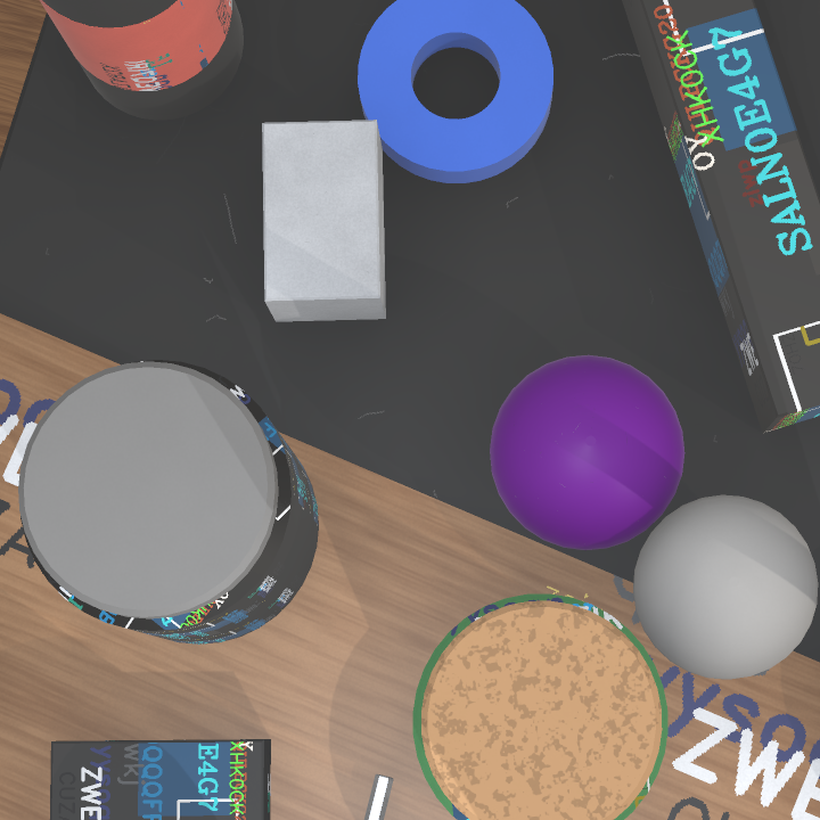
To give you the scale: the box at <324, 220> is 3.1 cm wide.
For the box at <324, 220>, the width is 3.1 cm.
